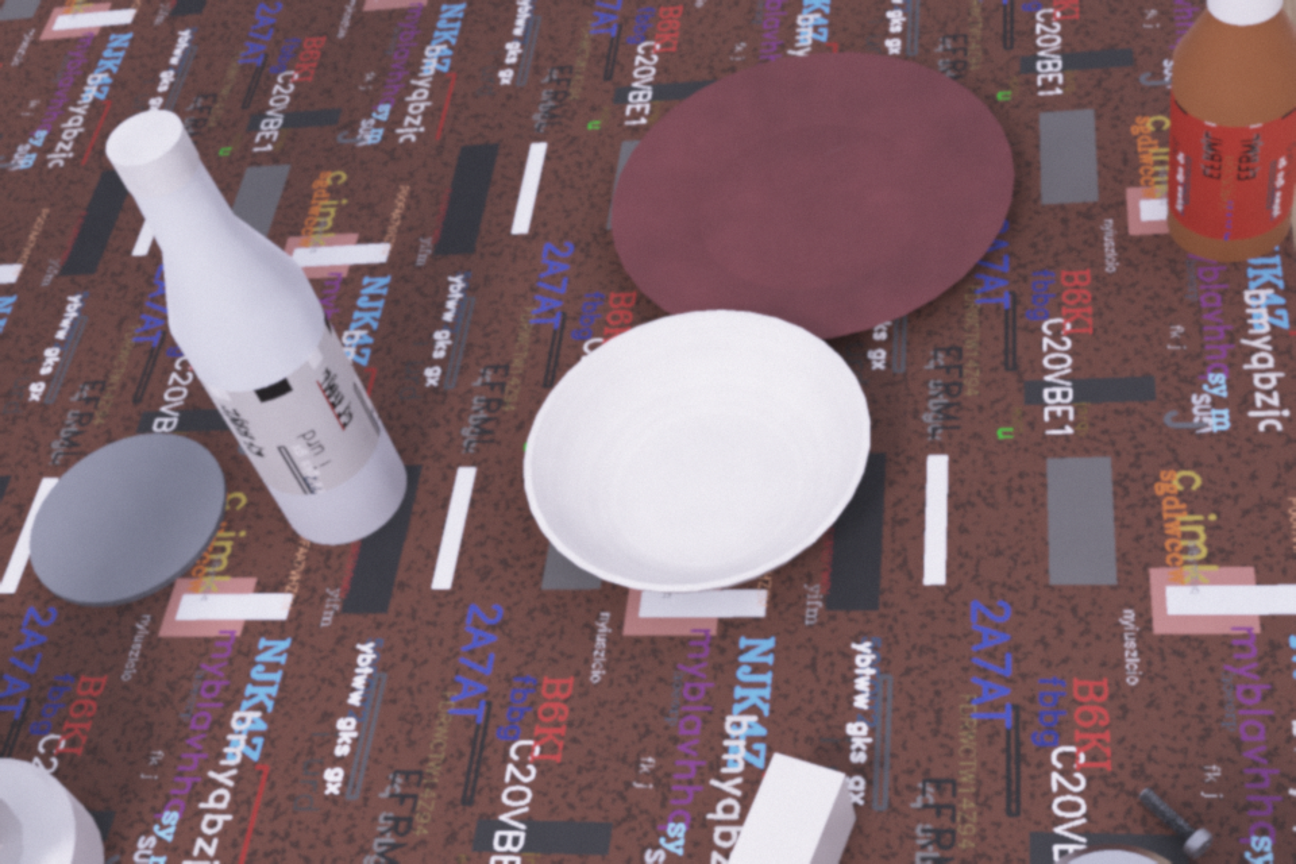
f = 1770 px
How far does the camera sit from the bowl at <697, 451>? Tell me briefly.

That's 813 millimeters.

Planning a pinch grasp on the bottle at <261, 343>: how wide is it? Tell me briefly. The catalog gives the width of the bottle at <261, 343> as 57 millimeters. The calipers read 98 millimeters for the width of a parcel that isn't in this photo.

It's 57 millimeters.

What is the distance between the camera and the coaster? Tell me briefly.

843 millimeters.

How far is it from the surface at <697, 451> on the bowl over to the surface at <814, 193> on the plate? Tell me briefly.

It comes to 165 millimeters.

